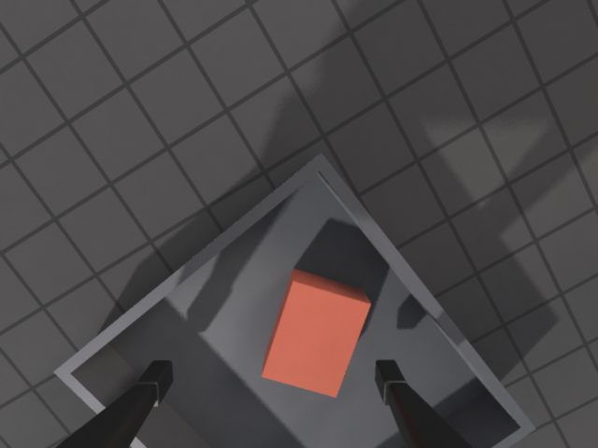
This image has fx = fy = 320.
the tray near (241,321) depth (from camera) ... 158 millimetres.
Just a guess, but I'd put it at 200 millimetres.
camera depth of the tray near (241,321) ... 158 millimetres.
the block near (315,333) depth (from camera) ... 140 millimetres.
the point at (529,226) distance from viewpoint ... 156 millimetres.
